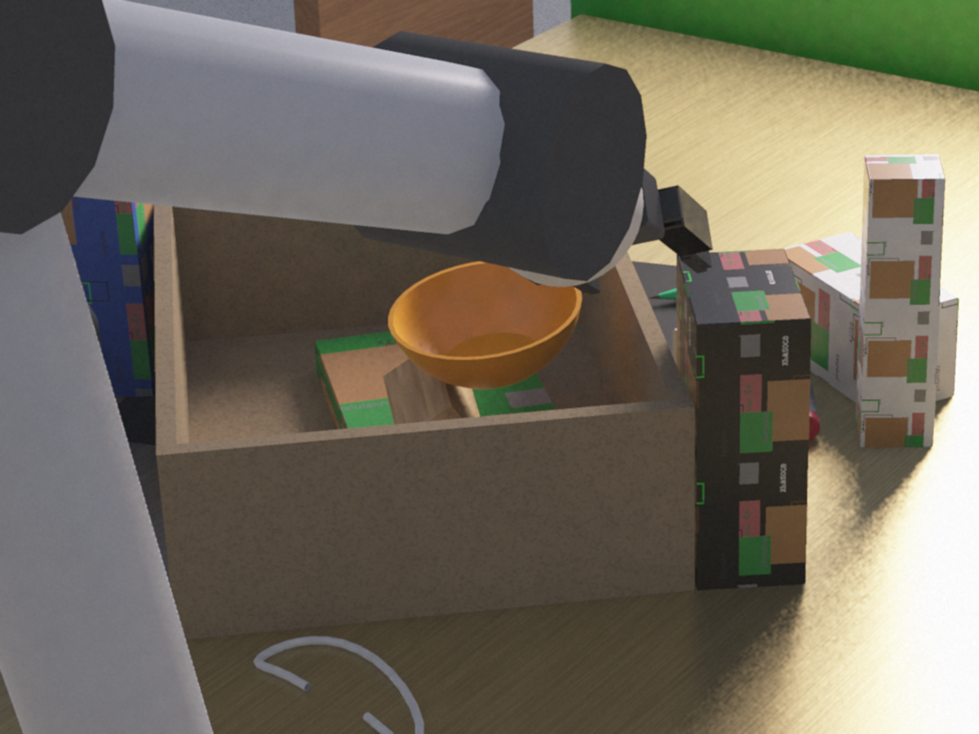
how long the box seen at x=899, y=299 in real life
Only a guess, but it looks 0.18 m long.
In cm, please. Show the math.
Distance: about 157.7 cm
Endpoints: (896, 447), (905, 154)
Apparent size = sqrt((905 - 896)^2 + (447 - 154)^2) = 293 px
Focal length: about 2510 px
Real size = distance * apparent size / focal length = 157.7 * 293 / 2510 = 18.4 cm
